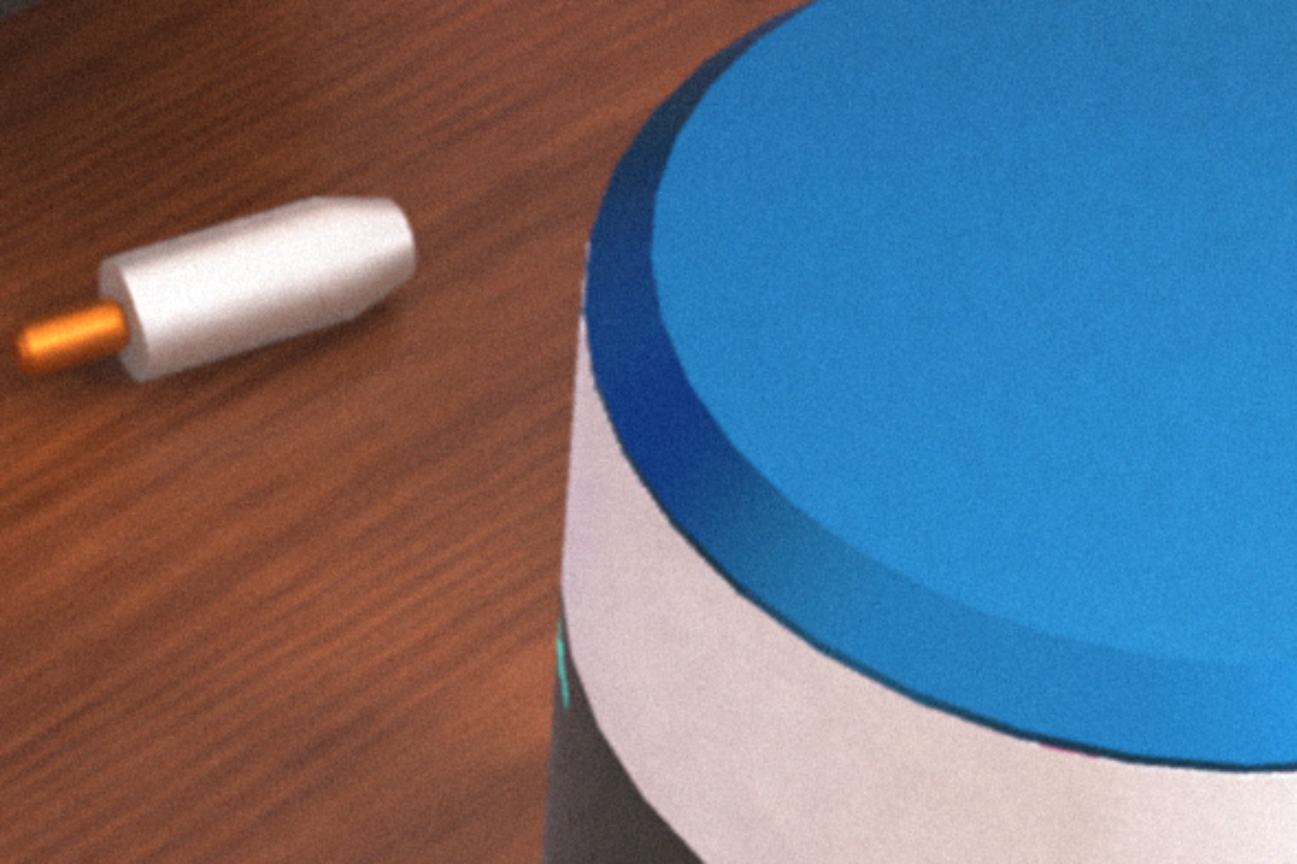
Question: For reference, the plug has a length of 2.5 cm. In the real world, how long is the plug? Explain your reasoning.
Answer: True size ≈ 2.5 cm (your figure)
Answer: 2.5 cm
